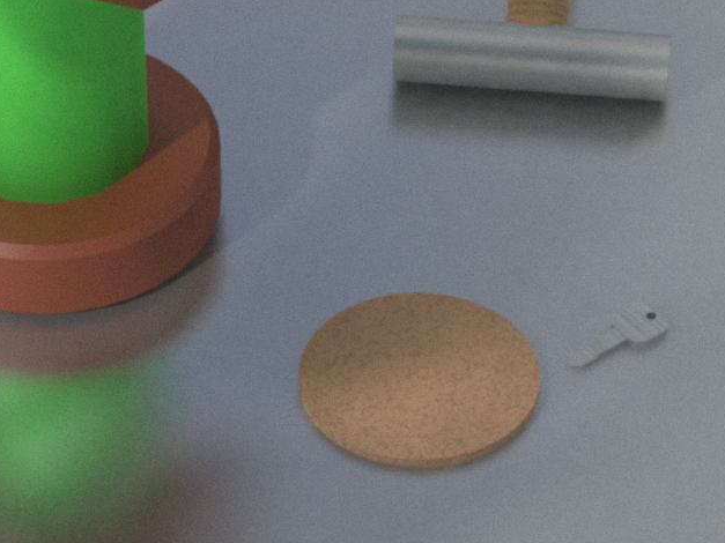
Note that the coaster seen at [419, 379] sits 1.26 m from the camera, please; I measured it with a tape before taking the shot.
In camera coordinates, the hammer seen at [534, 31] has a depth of 1.35 m.
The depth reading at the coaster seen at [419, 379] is 1.26 m.
